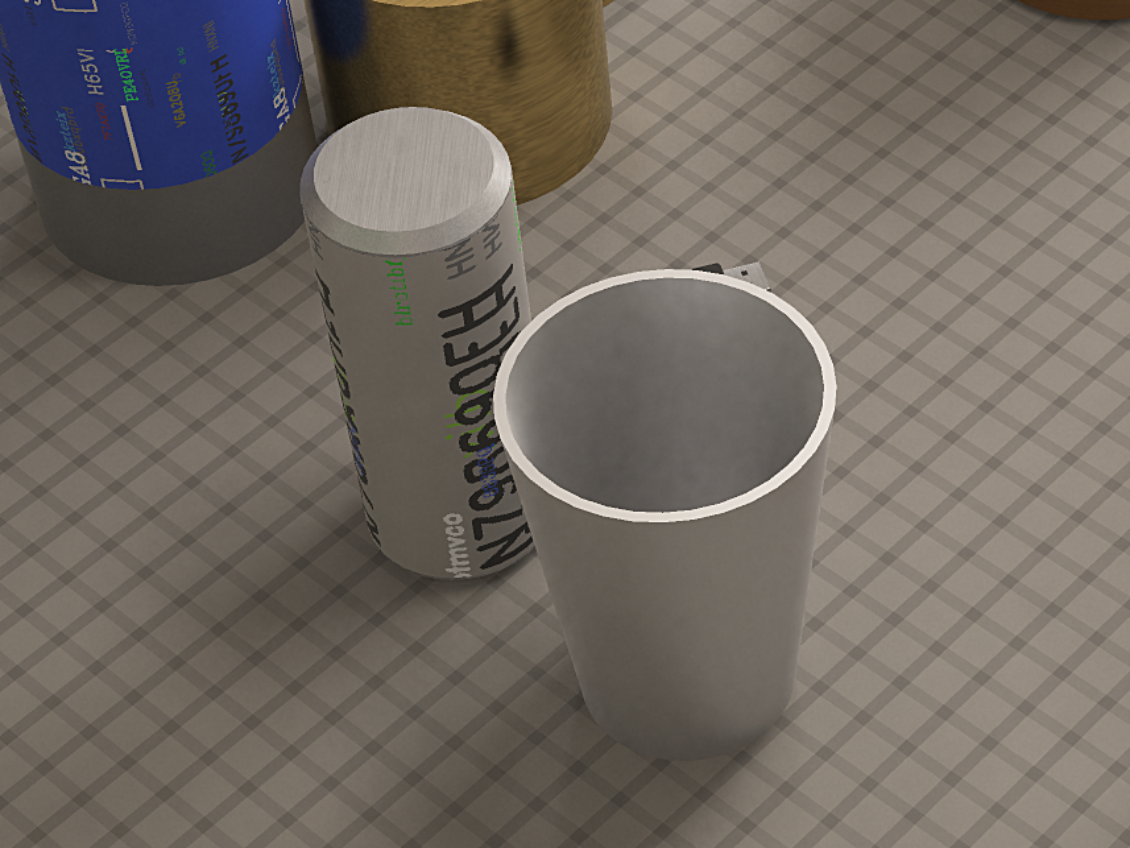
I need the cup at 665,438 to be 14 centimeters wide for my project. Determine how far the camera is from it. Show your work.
Real size ≈ 7.6 cm
Edge pixels: (538, 557), (826, 465)
Size in pixels = √((826 − 538)² + (557 − 465)²) = 302 px
Focal length ≈ 3060 px
Depth = focal length × real size / size in pixels = 3060 × 7.6 / 302 = 77.0 cm
